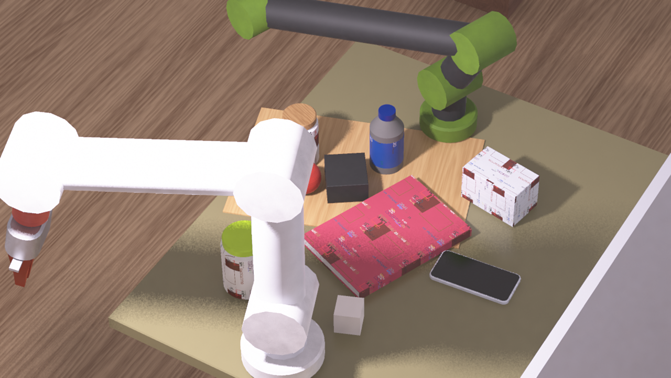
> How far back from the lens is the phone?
Around 3.02 metres.
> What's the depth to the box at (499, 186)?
3.07 metres.
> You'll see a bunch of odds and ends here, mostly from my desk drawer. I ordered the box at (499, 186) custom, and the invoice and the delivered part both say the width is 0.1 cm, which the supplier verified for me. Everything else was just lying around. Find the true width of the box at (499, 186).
I think there's been a mix-up: it looks like 0.1 metres, not 0.1 cm.
